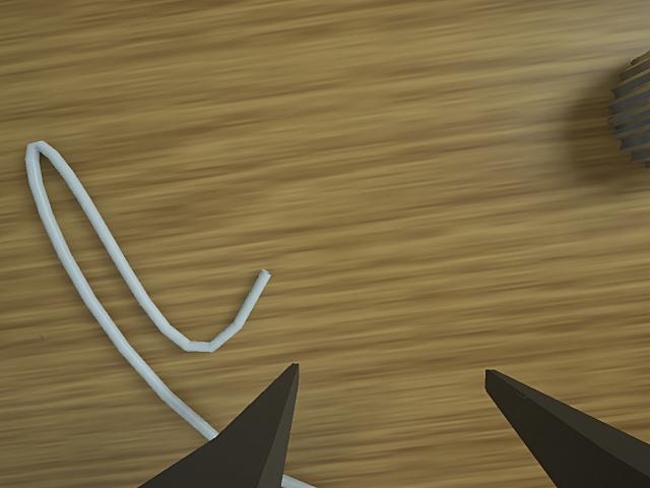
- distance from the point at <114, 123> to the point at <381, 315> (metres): 0.13
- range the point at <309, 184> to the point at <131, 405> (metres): 0.12
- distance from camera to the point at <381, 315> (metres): 0.13
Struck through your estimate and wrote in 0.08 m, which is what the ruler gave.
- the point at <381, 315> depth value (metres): 0.08
